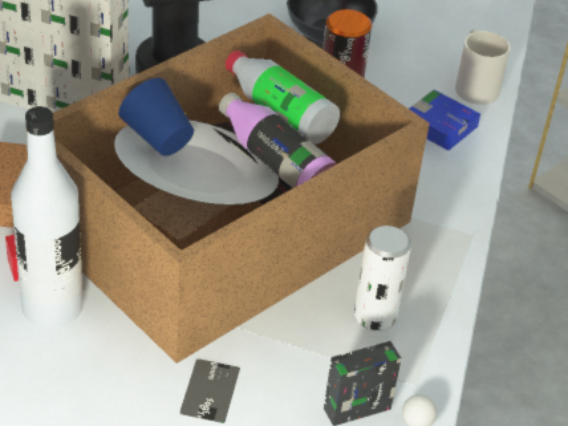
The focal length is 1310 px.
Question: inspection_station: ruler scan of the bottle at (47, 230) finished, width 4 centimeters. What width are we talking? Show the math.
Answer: Real span ≈ 4.0 cm (as stated)
There's nothing to calculate: the width is 4.0 cm.
